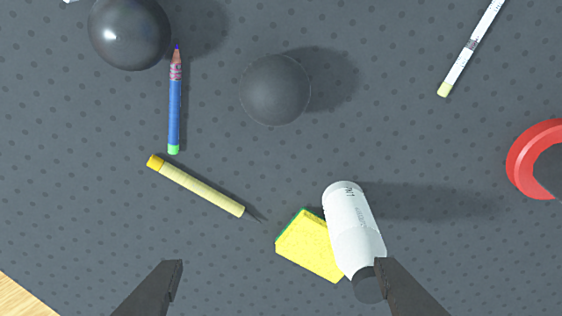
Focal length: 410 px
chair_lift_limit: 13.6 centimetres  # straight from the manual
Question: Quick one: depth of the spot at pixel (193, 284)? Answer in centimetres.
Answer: Around 51.8 centimetres.

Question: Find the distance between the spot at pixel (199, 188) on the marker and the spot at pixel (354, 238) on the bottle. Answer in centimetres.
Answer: It's about 17.3 centimetres.

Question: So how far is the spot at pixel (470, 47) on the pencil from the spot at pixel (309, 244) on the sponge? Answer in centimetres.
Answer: roughly 26 centimetres

